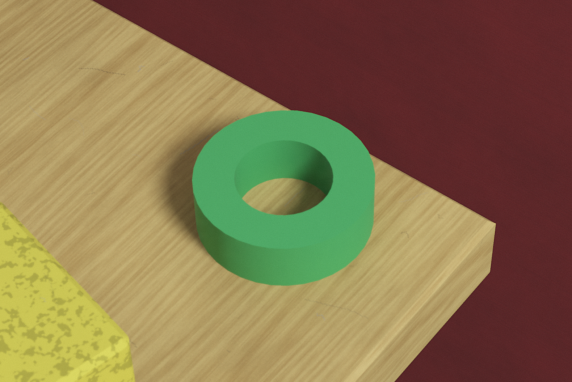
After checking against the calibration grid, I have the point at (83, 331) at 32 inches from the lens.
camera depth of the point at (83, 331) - 32 inches
